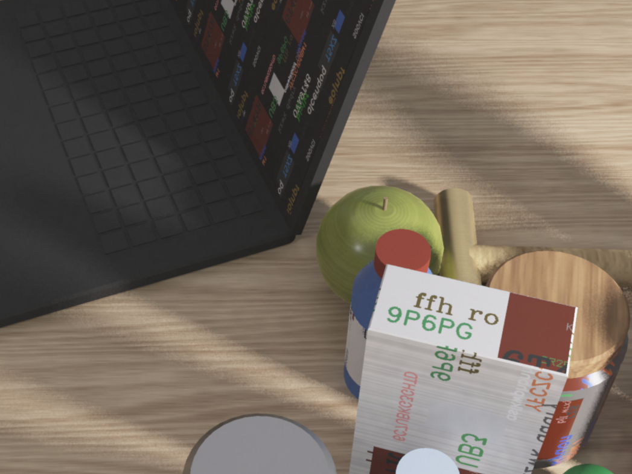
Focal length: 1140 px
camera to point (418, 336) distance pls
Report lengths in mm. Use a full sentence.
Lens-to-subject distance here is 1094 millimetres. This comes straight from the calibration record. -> The distance between the lens and point (418, 336) is 1094 millimetres.
